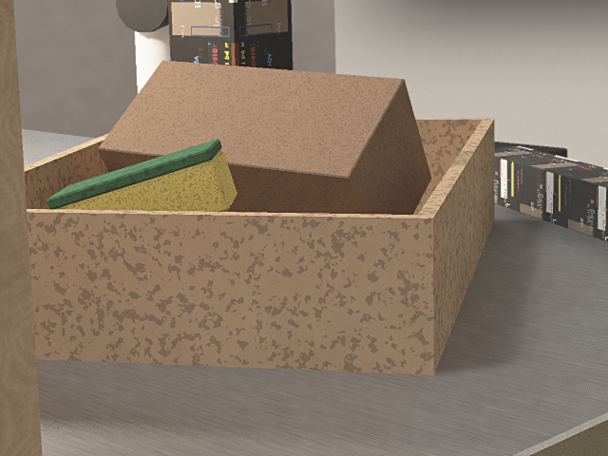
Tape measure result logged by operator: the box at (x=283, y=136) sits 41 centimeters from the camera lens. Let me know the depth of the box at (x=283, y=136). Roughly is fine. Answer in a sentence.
The stated value is 41 centimeters.

